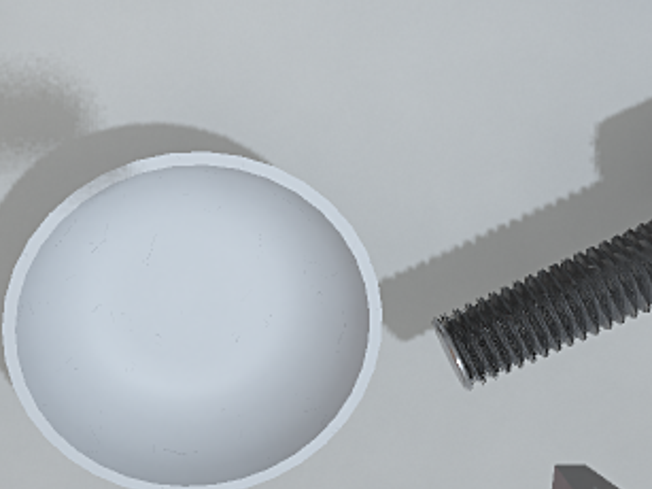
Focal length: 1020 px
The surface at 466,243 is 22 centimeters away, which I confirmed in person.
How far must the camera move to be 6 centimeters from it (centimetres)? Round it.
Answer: 16 centimeters
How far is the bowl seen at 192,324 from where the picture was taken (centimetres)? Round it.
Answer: Approx. 21 centimeters
